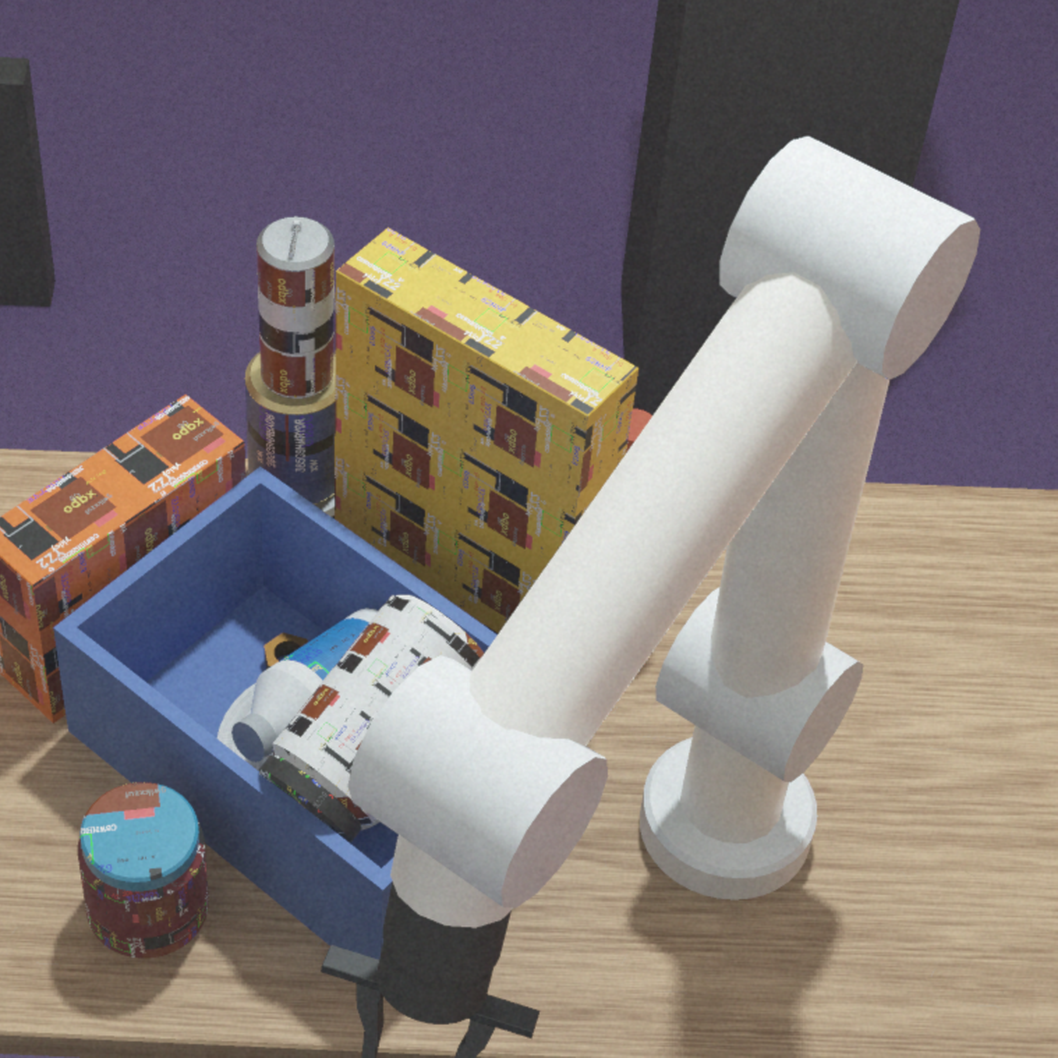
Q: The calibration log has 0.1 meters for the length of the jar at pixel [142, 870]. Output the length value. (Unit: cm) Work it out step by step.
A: True size = 10.0 cm (your figure)
There's nothing to calculate: the length is 10.0 cm.
